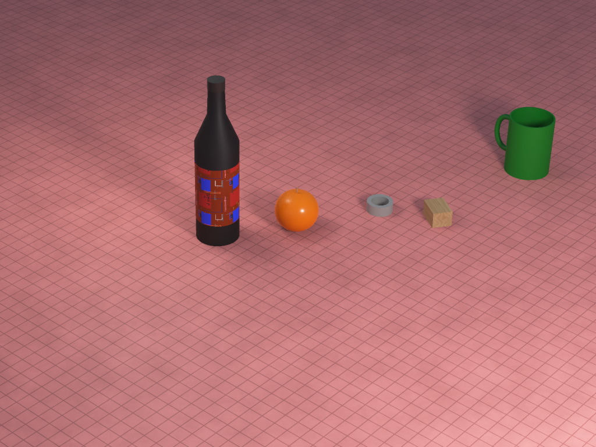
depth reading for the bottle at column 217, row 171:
2.4 m
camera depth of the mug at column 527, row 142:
2.6 m
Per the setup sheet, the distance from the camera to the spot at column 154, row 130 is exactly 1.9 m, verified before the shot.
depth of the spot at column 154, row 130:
1.9 m
